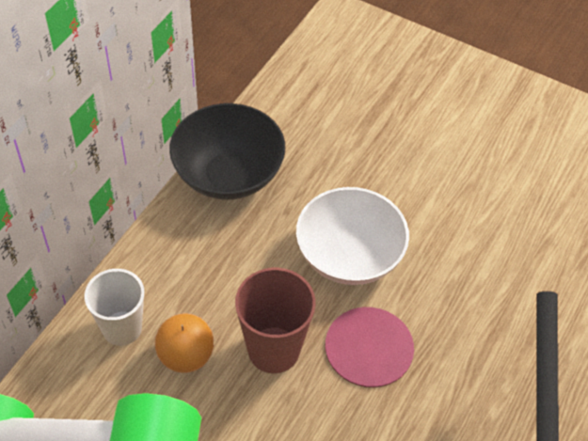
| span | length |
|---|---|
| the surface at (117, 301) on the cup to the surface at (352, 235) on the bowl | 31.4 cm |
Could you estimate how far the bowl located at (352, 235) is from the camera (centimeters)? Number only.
129.7
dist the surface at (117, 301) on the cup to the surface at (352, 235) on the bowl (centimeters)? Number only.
31.4
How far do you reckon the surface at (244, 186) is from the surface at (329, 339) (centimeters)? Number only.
25.3
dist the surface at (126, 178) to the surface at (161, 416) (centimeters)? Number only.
114.2
